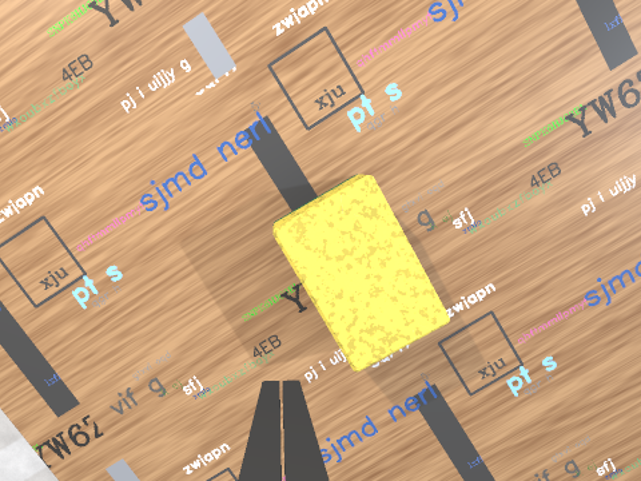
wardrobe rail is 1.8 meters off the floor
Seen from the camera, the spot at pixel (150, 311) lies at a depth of 0.266 meters.
